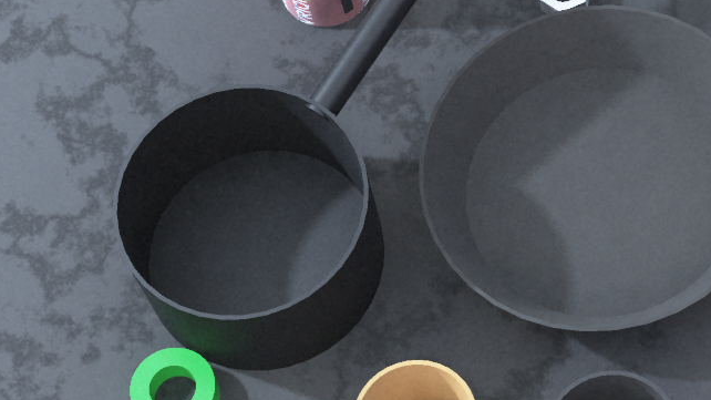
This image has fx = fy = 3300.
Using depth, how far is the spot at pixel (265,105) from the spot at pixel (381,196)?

about 11 centimetres

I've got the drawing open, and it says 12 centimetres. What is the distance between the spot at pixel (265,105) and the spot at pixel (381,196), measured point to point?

12 centimetres

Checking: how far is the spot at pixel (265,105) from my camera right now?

about 251 centimetres

